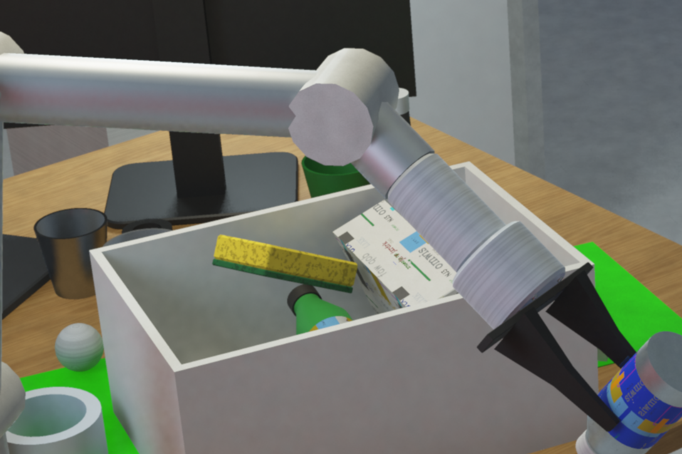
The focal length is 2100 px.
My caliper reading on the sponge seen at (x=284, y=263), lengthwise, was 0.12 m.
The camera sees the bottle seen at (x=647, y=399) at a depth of 1.31 m.
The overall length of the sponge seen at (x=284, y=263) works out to 0.12 m.
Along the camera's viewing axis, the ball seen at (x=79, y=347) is 1.87 m out.
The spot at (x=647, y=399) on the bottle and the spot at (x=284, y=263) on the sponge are 0.47 m apart.
